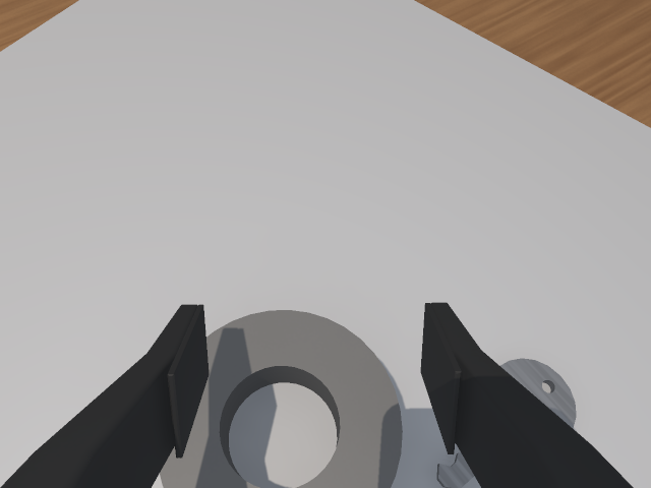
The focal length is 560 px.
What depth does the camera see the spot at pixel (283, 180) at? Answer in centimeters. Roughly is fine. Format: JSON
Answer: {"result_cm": 21}
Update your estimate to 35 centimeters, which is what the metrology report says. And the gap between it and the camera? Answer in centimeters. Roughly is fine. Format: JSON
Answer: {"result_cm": 35}
